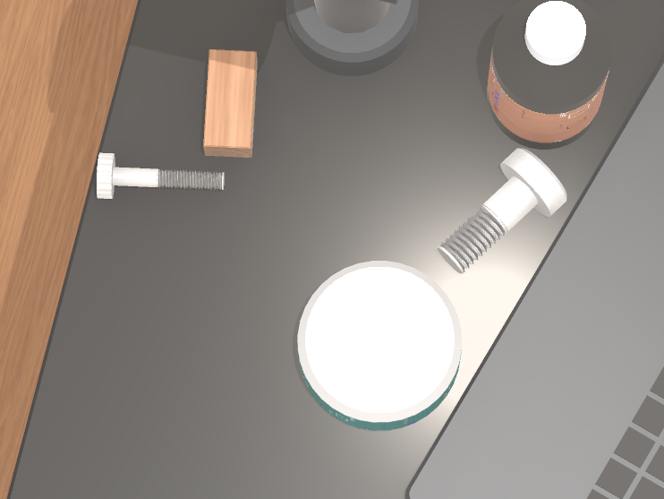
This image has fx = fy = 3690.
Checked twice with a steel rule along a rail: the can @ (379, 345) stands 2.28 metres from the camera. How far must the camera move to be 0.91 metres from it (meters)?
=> 1.37 metres
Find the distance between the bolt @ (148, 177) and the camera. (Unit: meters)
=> 2.33 metres
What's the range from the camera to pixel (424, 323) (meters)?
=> 2.28 metres
